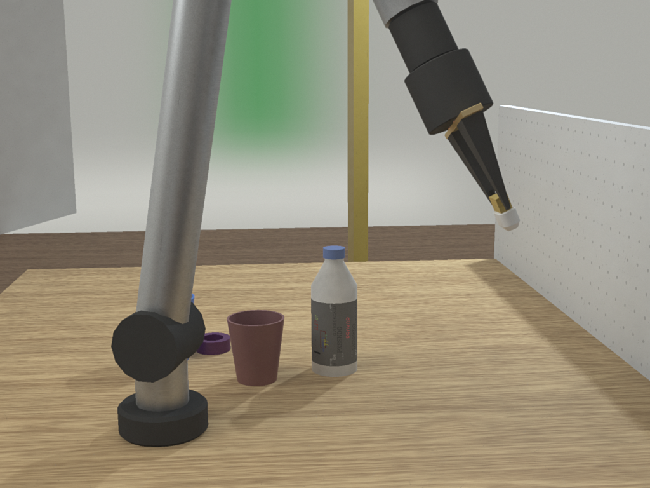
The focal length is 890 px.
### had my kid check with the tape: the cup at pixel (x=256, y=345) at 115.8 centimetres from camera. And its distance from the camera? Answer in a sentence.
The camera depth at the cup at pixel (x=256, y=345) is 115.8 centimetres.

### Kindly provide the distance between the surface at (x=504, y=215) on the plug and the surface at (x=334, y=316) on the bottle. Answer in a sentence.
The distance from the surface at (x=504, y=215) on the plug to the surface at (x=334, y=316) on the bottle is 37.5 centimetres.

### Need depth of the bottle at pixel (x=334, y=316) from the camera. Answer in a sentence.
The bottle at pixel (x=334, y=316) is at a depth of 119.5 centimetres.

